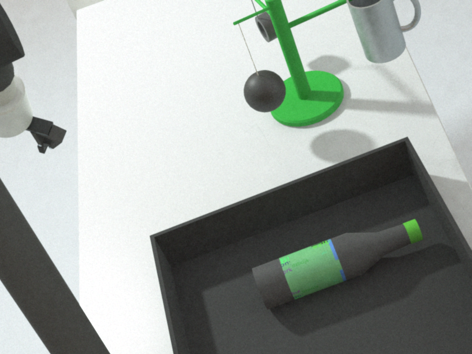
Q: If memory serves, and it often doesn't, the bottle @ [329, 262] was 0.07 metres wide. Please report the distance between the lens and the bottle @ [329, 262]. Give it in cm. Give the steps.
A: Real size ≈ 5.8 cm
Endpoints: (331, 238), (346, 279)
Size in pixels = √((346 − 331)² + (279 − 238)²) = 44 px
Focal length ≈ 920 px
Depth = focal length × real size / size in pixels = 920 × 5.8 / 44 = 121.3 cm
